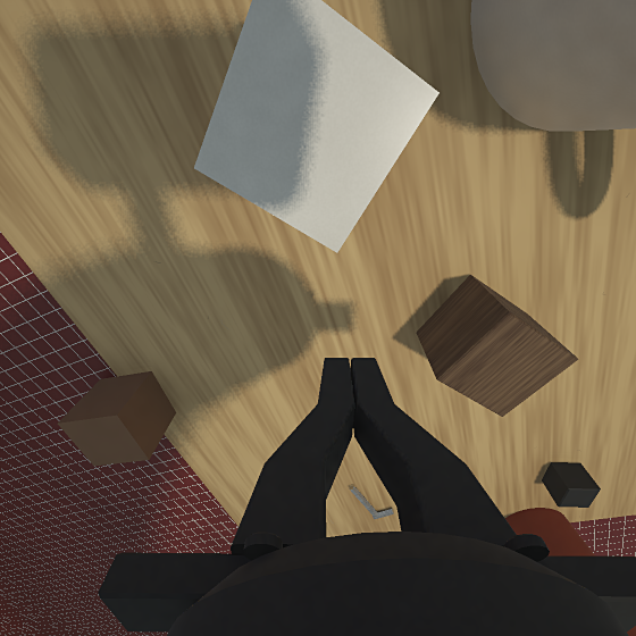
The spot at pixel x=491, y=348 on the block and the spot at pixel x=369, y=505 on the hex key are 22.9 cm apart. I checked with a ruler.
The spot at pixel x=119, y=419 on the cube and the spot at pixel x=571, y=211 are 29.8 cm apart.
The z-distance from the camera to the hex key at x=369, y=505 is 30.9 cm.
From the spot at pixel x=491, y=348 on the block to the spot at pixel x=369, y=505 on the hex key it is 22.9 cm.
